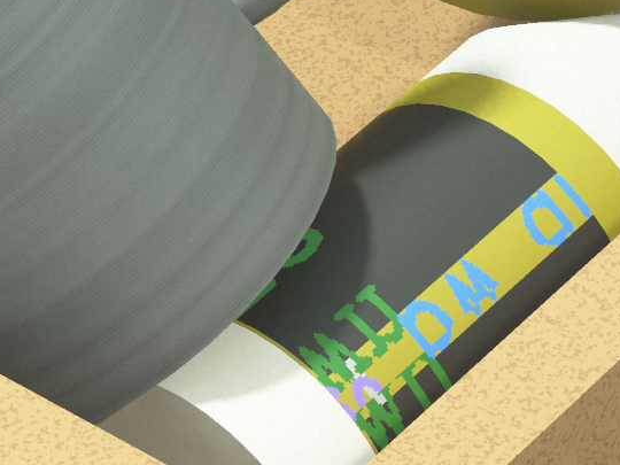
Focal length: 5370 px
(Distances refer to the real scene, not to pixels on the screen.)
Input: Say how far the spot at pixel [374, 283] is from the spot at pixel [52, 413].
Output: around 6.4 centimetres
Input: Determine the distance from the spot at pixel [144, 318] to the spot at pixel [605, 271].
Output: around 6 centimetres
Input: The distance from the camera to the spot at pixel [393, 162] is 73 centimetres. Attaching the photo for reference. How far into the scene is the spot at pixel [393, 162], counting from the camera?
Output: 73 centimetres
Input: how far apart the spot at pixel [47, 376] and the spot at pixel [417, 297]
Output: around 5.3 centimetres
